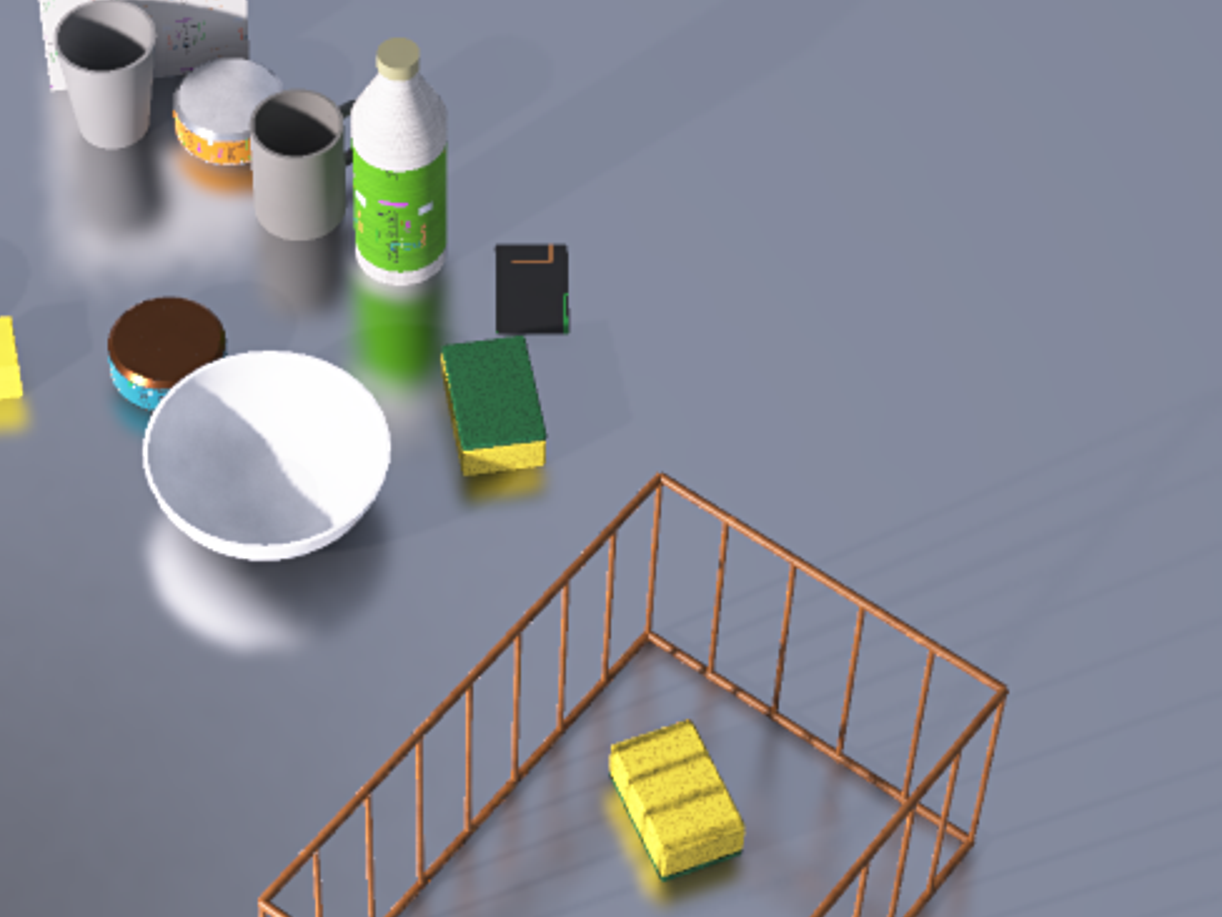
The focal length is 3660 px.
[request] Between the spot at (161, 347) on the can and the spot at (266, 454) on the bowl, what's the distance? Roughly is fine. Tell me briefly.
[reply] roughly 11 cm
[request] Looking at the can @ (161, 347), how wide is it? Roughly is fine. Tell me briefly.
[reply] 9 cm or so.
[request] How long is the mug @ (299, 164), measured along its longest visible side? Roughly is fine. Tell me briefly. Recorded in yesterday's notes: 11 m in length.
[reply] 11 m can't be right. It looks like about 11 cm.
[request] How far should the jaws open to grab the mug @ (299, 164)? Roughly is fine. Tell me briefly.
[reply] Around 7 cm, I'd say.
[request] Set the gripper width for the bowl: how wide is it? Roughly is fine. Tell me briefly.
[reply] It's about 17 cm across.
